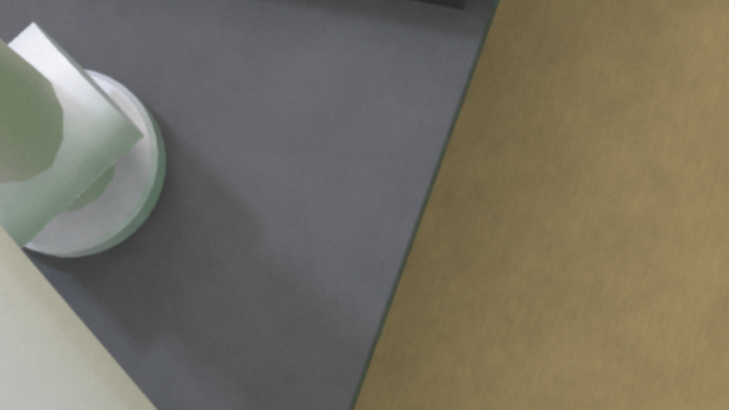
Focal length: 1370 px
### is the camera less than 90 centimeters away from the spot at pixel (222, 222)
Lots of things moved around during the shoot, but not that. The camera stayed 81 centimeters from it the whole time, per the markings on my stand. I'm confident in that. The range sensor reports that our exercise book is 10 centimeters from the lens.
Yep.

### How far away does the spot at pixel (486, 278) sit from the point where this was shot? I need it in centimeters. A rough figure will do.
134 centimeters.

